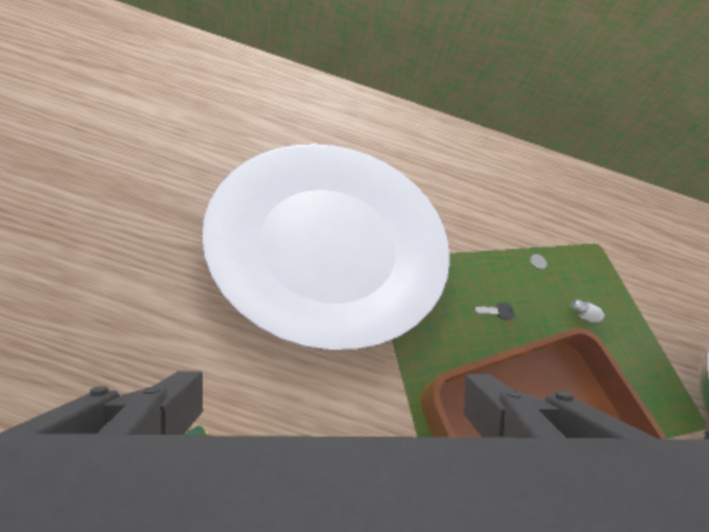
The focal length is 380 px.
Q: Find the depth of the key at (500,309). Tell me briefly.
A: Somewhere near 434 millimeters.
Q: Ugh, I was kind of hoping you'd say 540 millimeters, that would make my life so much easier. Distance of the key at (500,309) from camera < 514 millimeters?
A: Yes
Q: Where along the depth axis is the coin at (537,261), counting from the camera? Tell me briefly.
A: About 486 millimeters.
